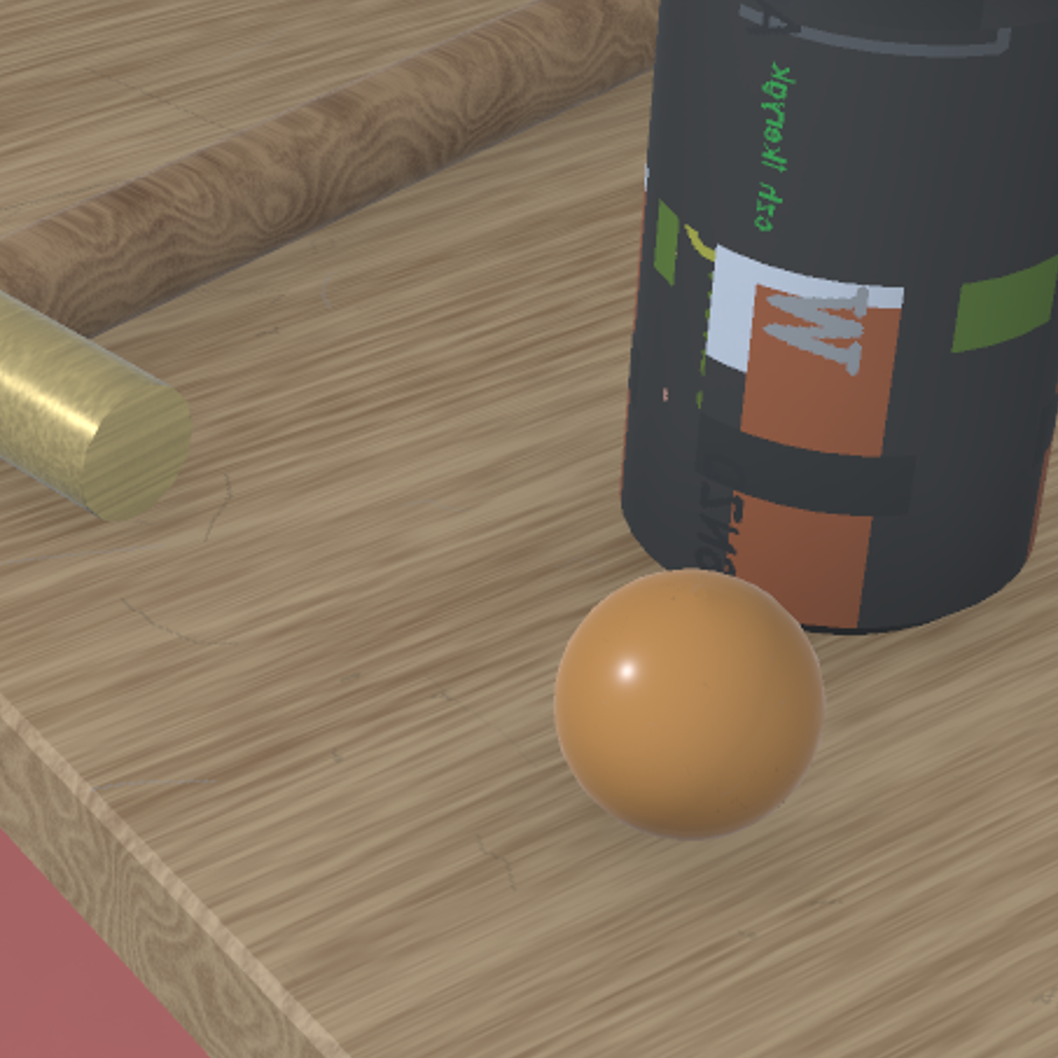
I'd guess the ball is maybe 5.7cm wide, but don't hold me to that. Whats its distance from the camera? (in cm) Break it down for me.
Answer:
Real span ≈ 4.1 cm
Endpoints: (554, 705), (823, 705)
Apparent span = 823 − 554 = 269 px
Focal length ≈ 3140 px
Depth = focal length × real span / apparent span = 3140 × 4.1 / 269 = 47.9 cm
